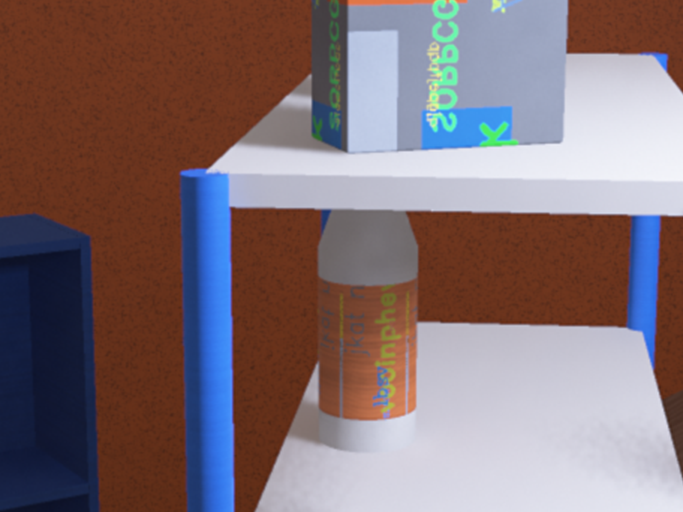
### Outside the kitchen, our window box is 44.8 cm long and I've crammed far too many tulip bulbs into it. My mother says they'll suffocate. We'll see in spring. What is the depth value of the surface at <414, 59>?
about 60.6 cm

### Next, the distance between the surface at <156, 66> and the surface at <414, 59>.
about 272.5 cm

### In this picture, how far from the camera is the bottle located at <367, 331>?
about 75.9 cm

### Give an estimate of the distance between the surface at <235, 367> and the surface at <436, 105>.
about 278.9 cm

